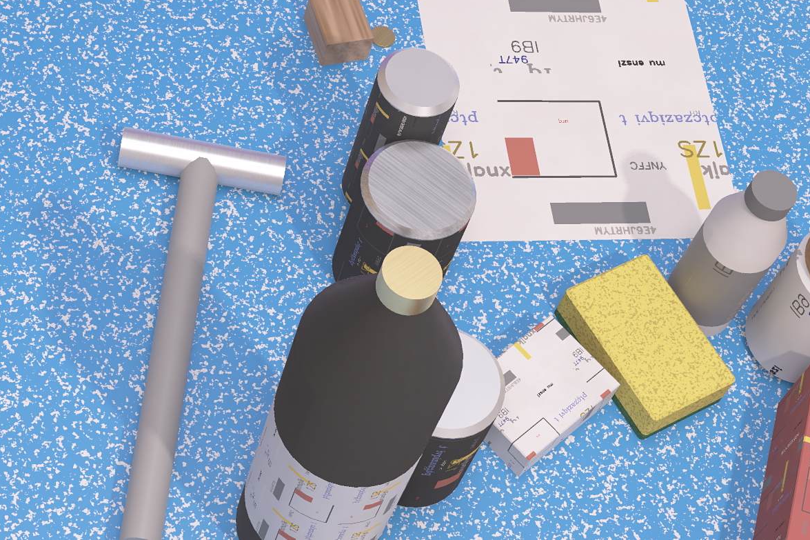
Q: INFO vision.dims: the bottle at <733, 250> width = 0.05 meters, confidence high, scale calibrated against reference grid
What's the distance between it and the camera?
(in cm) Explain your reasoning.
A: True size = 5.0 cm (given)
Opposite edges: (702, 224), (766, 271)
Apparent size = sqrt((766 - 702)**2 + (271 - 224)**2) = 79 px
Focal length ~ 1950 px
Distance = focal length * true size / apparent size = 1950 * 5.0 / 79 = 123.4 cm
